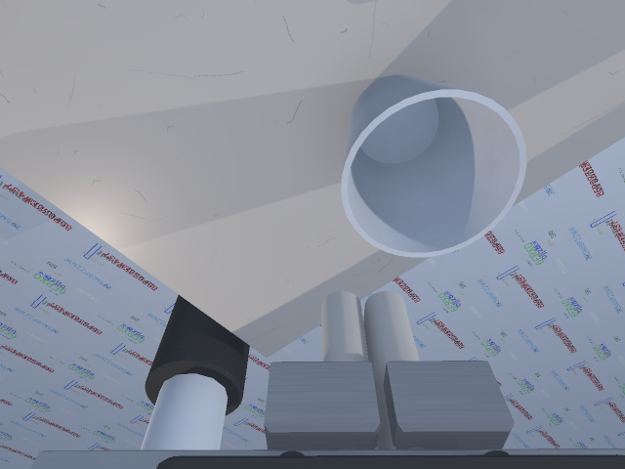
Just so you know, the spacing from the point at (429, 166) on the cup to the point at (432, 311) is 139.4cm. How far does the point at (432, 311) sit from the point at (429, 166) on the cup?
139.4cm

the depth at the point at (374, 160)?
26.8cm

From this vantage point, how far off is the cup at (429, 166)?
25.4cm

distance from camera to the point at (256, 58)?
23.6cm

